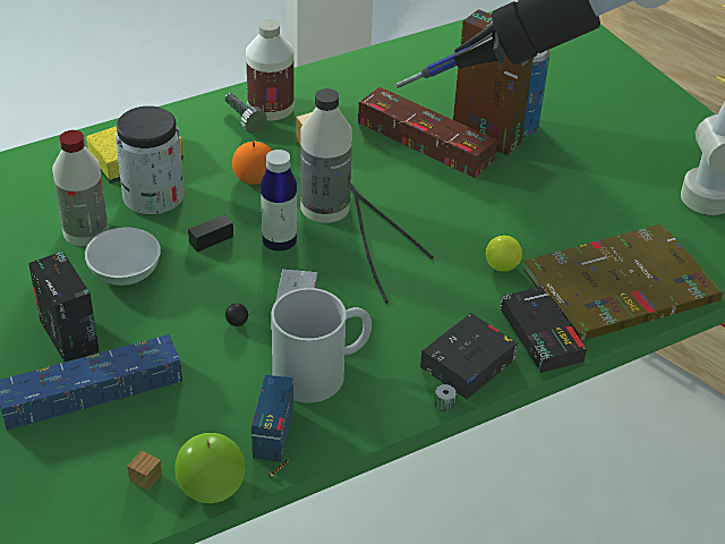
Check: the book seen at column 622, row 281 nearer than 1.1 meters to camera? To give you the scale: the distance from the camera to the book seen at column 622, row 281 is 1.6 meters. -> no
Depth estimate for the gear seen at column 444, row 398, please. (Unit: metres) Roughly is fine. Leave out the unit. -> 1.4
